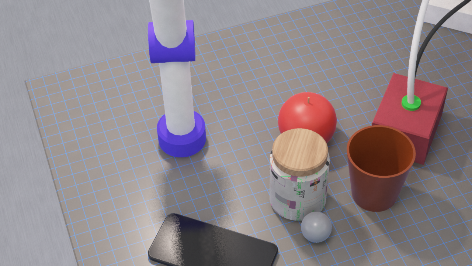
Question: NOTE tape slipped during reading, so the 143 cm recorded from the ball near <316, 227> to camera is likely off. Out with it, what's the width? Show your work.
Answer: Depth ≈ 114.6 cm
Edge pixels: (305, 237), (327, 216)
Apparent size = sqrt((327 - 305)^2 + (237 - 216)^2) = 30 px
Focal length ≈ 890 px
Real size = depth * apparent size / focal length = 114.6 * 30 / 890 = 3.9 cm
